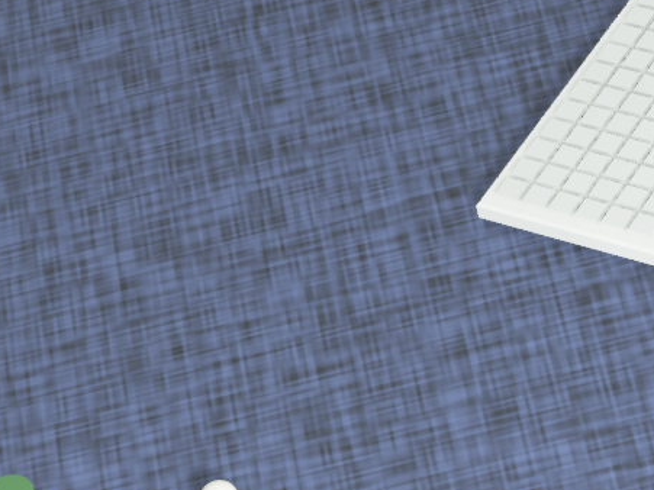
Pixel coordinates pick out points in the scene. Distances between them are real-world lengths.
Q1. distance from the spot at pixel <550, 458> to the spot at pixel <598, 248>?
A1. Around 0.17 metres, point to point.

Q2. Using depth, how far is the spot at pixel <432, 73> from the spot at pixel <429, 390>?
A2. About 0.29 metres.

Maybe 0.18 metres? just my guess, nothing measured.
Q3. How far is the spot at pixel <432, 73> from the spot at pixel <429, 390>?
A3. Close to 0.29 metres.

